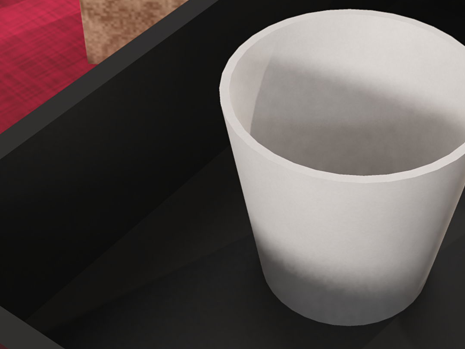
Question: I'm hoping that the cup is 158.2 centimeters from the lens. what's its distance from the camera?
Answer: The distance between the lens and the cup is 40.4 centimeters.

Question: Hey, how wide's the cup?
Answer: The true width of the cup is 8 centimeters.

